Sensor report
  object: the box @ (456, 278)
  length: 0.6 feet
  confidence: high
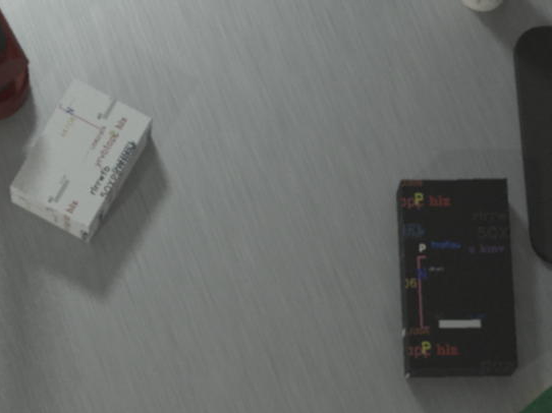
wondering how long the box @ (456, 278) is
0.6 feet
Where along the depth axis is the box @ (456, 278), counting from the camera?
7.1 feet
